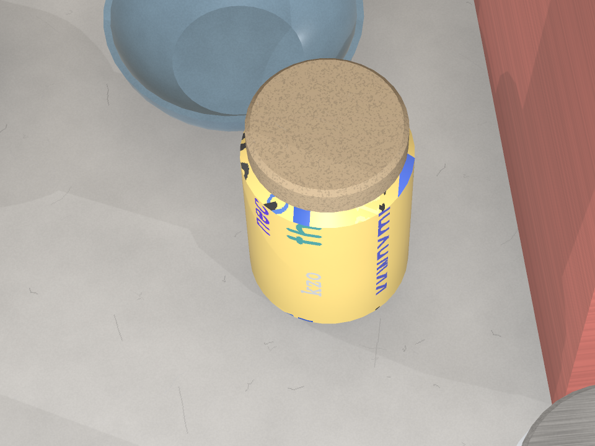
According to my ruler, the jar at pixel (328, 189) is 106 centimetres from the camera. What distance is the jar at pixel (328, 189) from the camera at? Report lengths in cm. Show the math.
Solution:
Depth = 106.0 cm (given)
No estimate is needed, so the answer is 106.0 cm.
